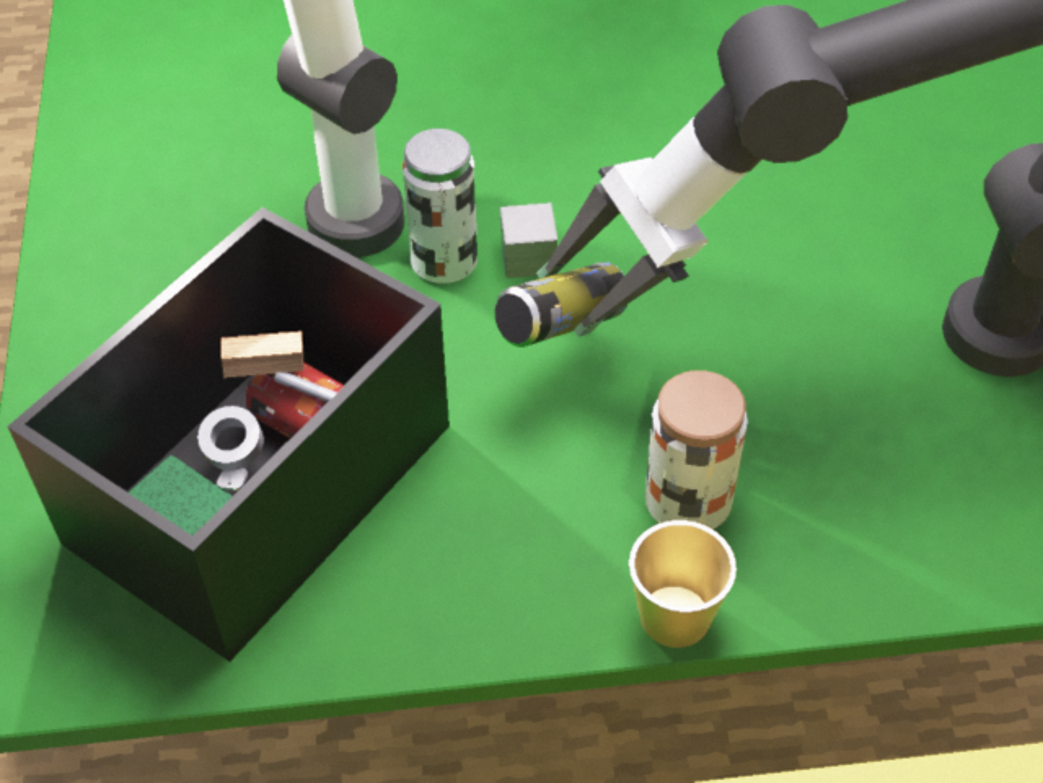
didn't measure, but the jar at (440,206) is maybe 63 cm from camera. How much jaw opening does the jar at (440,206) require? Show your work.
Distance ≈ 141.9 cm
Edge pixels: (406, 207), (474, 204)
Apparent span = √((474 − 406)² + (207 − 204)²) = 68 px
Focal length ≈ 1480 px
Physical span = distance × apparent span / focal length = 141.9 × 68 / 1480 = 6.5 cm
